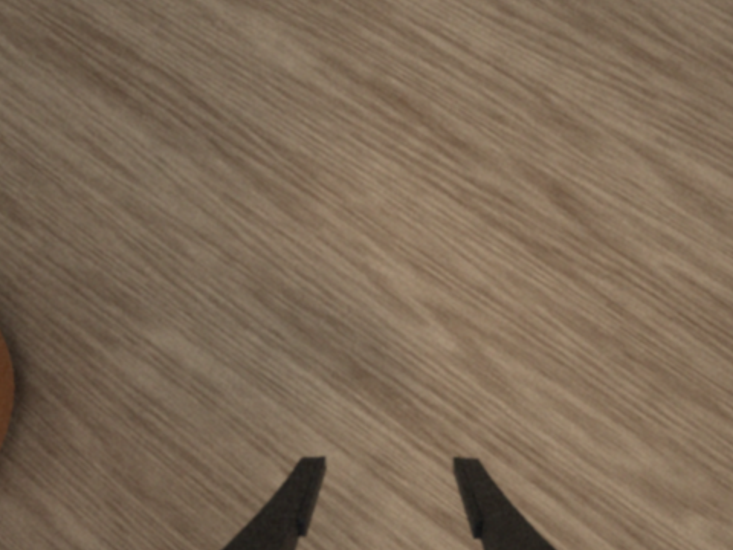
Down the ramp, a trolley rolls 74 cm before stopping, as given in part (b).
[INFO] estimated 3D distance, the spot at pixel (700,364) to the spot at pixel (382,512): 15 cm.
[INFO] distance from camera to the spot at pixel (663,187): 19 cm.
